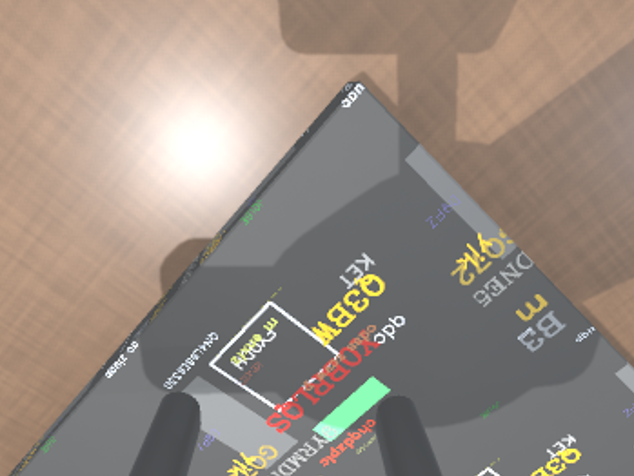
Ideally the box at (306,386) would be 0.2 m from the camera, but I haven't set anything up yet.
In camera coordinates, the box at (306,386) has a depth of 0.16 m.
